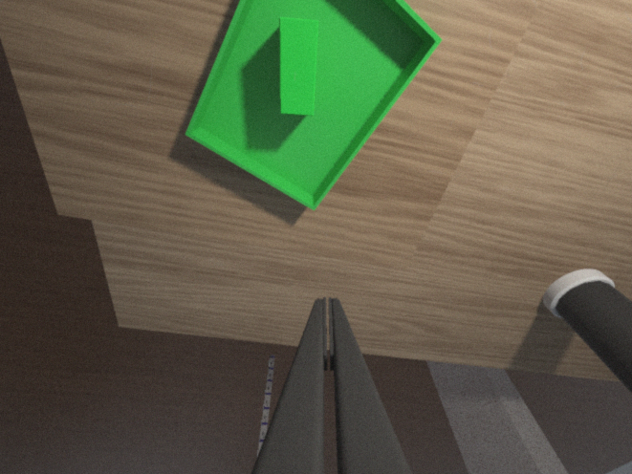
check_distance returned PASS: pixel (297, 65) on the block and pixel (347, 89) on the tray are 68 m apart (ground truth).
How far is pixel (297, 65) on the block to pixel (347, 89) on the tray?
Roughly 68 millimeters. The 68 m figure must have the wrong number or unit.
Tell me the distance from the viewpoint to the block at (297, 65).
Roughly 233 millimeters.
